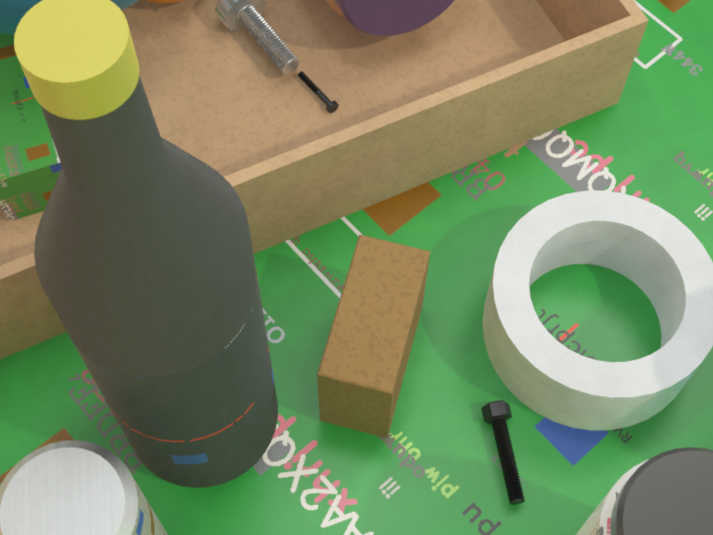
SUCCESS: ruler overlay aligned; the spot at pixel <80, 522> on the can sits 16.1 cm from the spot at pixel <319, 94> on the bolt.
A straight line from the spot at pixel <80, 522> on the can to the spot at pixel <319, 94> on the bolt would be 16.1 cm long.
